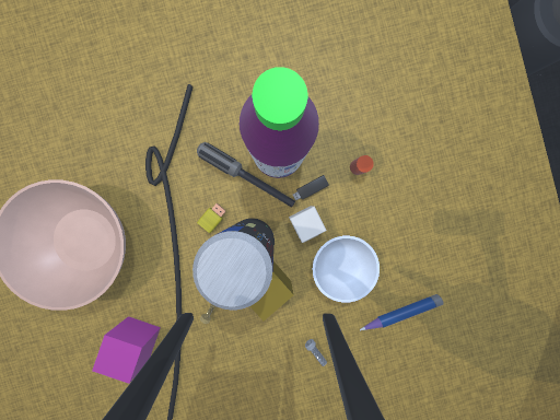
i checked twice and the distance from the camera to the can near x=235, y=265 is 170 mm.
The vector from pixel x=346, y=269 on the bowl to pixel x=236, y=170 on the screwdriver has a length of 186 mm.
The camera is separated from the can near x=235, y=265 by 170 mm.
